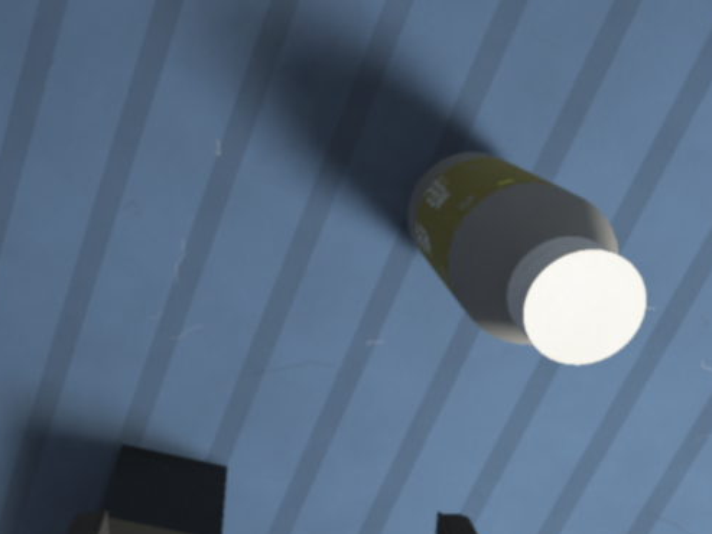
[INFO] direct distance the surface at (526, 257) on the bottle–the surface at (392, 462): 15.3 centimetres
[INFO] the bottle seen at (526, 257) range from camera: 19.4 centimetres
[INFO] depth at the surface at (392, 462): 31.6 centimetres
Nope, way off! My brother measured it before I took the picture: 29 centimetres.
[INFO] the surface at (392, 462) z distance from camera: 29 centimetres
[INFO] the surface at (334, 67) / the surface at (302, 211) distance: 5 centimetres
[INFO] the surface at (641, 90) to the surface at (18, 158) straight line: 21.2 centimetres
